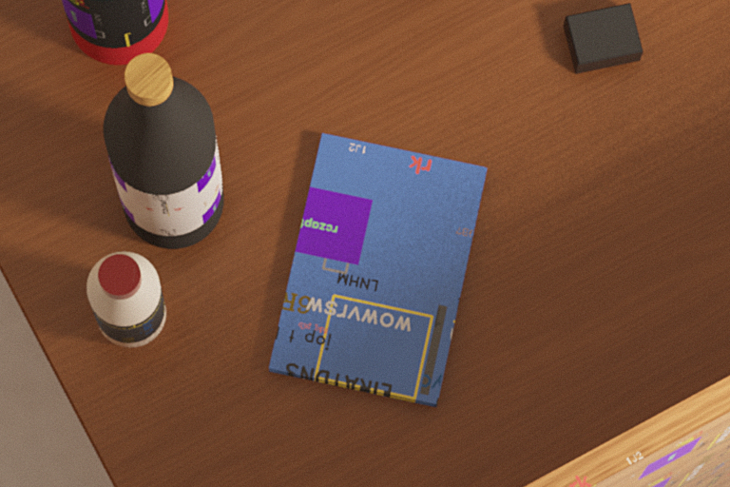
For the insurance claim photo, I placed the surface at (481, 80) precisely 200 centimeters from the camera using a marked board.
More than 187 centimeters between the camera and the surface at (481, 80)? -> yes
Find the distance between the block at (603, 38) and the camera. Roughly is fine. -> about 198 centimeters
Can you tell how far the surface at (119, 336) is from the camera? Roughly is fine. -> about 191 centimeters
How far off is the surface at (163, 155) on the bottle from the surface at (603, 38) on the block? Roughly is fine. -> about 39 centimeters
